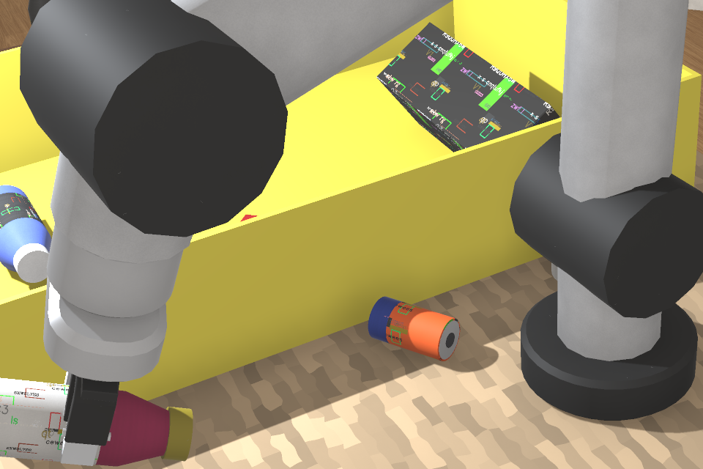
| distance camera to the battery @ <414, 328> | 99 cm |
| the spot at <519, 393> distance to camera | 96 cm |
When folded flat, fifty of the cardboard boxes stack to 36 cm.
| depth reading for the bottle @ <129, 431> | 75 cm |
